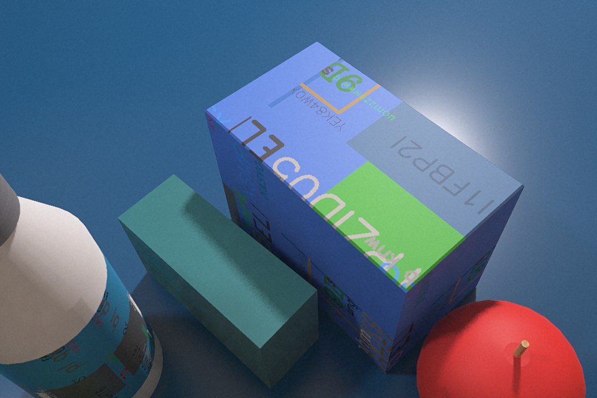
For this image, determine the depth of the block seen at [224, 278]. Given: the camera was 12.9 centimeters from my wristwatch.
approx. 22.8 centimeters
